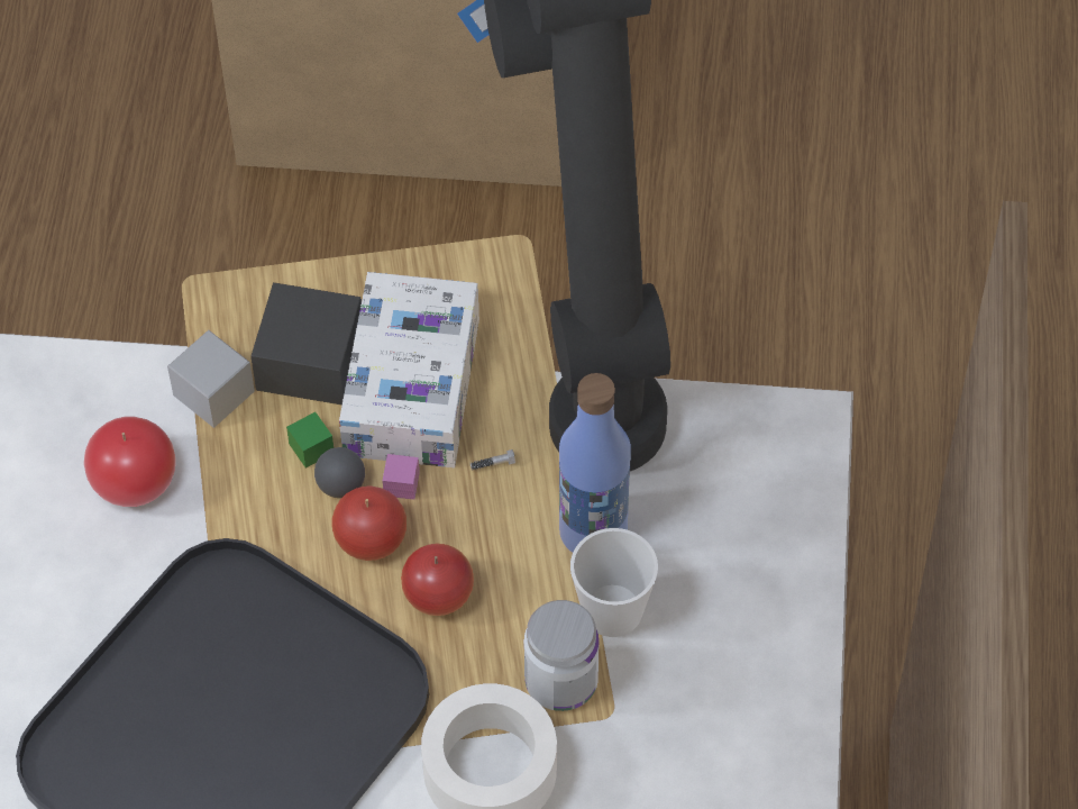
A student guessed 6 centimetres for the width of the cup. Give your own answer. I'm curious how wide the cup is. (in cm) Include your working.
Distance ≈ 253.3 cm
Endpoints: (570, 566), (649, 595)
Apparent size = sqrt((649 - 570)^2 + (595 - 566)^2) = 84 px
Focal length ≈ 3000 px
Physical size = distance * apparent size / focal length = 253.3 * 84 / 3000 = 7.1 cm
